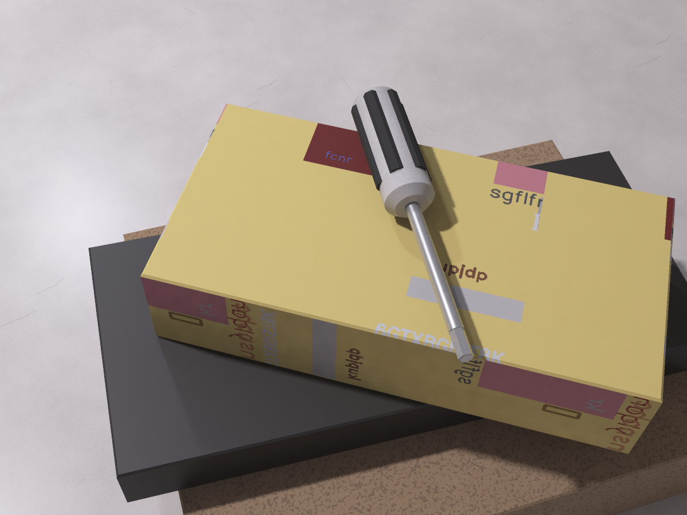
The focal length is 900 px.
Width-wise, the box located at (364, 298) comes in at 9 cm.
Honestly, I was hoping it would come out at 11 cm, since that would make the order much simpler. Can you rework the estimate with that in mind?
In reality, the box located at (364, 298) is 9 cm wide.
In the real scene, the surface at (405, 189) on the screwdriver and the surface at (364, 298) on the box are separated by 4 cm, point to point.
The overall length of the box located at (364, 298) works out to 17 cm.
